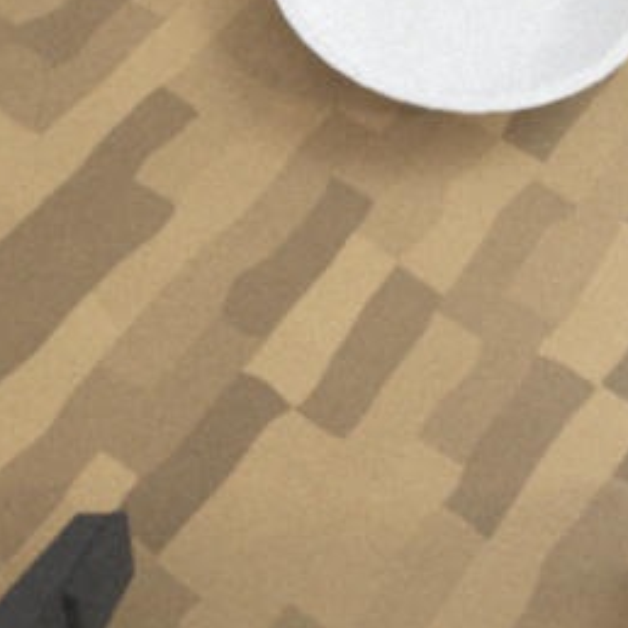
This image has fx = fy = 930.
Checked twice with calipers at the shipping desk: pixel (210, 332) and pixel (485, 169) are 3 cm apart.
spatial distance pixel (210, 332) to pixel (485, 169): 3 cm.
